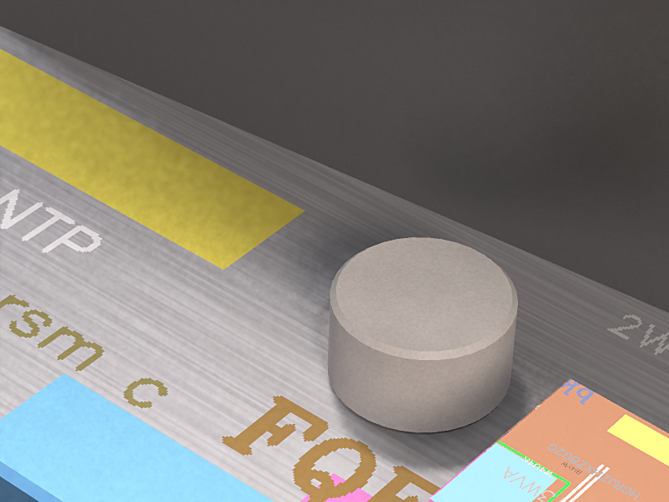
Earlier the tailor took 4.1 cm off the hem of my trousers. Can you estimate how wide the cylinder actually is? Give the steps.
Distance ~ 52.4 cm
Edges: (329, 331), (514, 337)
Apparent size = sqrt((514 - 329)**2 + (337 - 331)**2) = 185 px
Focal length ~ 2340 px
True size = distance * apparent size / focal length = 52.4 * 185 / 2340 = 4.1 cm
